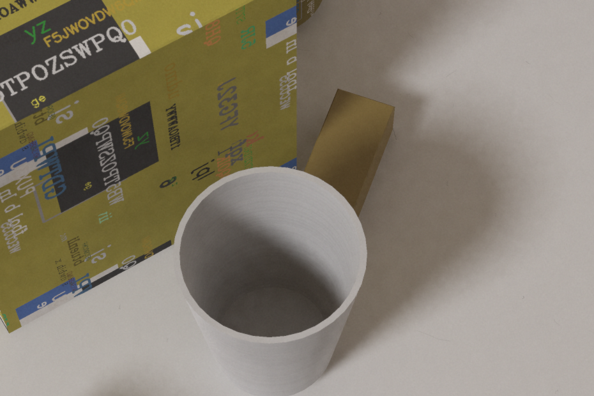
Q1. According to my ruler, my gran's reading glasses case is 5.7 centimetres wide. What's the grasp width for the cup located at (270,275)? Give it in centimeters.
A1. Close to 8.7 centimetres.

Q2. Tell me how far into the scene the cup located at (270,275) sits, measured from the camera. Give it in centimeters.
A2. Depth: 94.3 centimetres.

